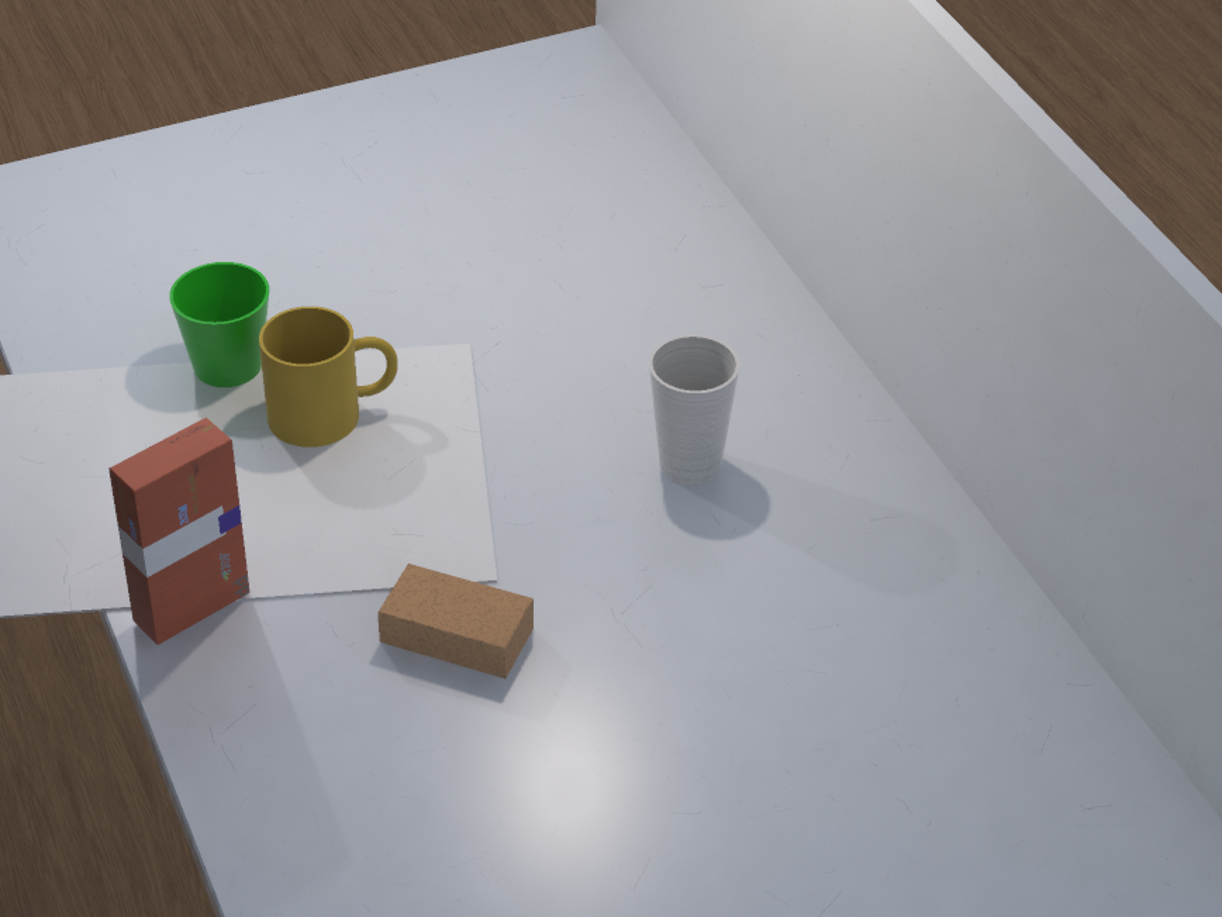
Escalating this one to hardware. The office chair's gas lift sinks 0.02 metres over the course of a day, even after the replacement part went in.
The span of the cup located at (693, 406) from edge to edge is 0.06 metres.
